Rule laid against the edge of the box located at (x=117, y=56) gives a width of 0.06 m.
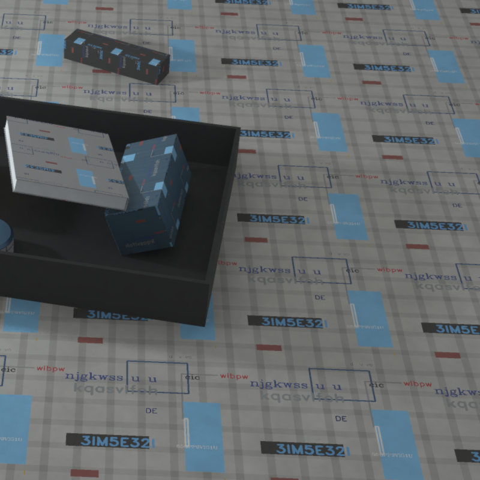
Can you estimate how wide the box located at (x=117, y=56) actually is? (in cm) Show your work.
Actual size ≈ 6.0 cm (from the question)
Answer: 6.0 cm
